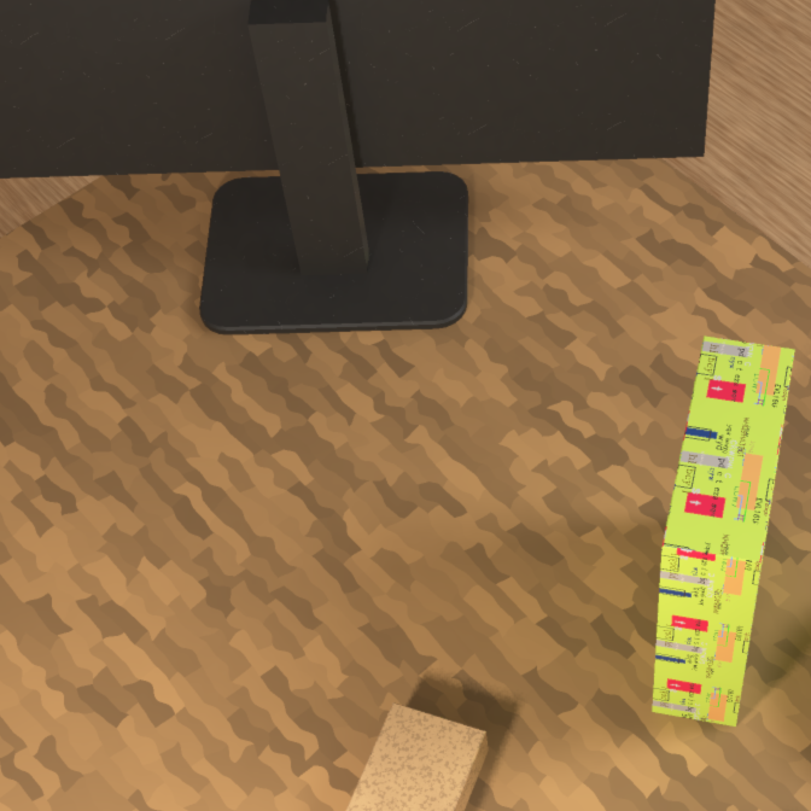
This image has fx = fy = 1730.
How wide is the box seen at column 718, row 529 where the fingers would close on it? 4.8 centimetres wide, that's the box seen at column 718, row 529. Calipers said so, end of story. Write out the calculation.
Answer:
True size = 4.8 cm, as given
So the width is 4.8 cm.
